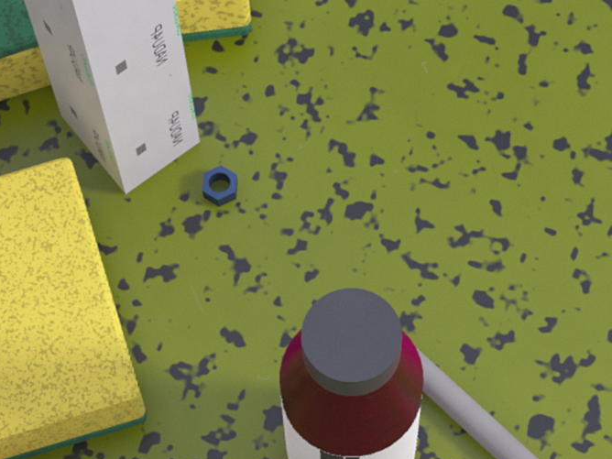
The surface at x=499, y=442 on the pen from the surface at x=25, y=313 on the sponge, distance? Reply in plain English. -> Around 17.6 centimeters.
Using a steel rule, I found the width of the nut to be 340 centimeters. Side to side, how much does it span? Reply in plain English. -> It looks closer to 1.3 centimeters, so I'd double-check that 340 centimeters.
